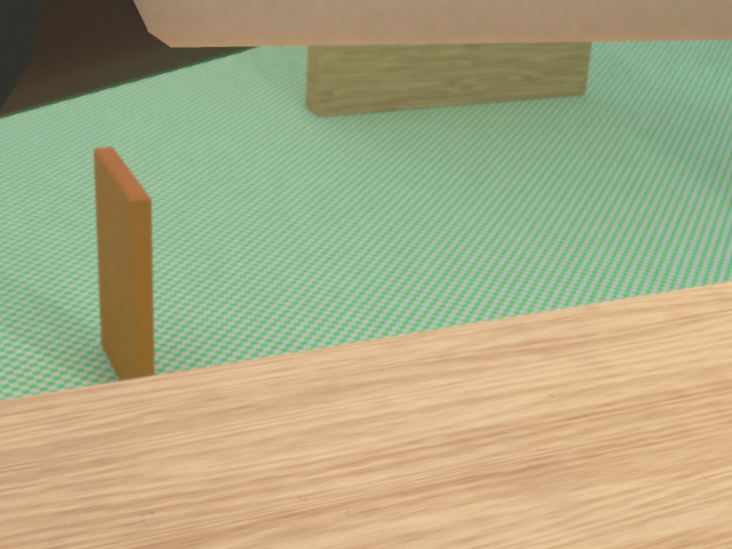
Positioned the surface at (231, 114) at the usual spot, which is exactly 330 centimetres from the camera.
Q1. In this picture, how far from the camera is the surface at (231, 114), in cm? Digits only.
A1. 330

